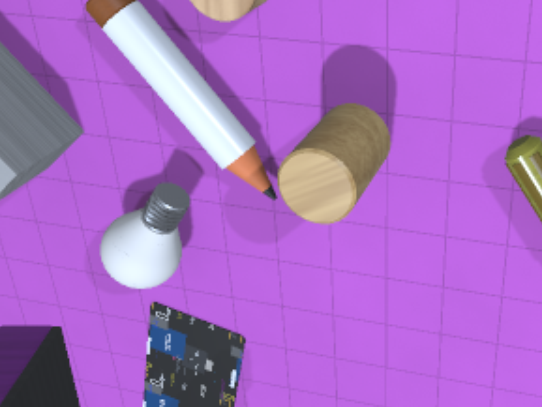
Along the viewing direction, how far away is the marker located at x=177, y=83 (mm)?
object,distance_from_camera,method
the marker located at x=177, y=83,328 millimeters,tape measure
328 millimeters.
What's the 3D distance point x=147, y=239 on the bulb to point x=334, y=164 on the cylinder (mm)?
~115 millimeters.
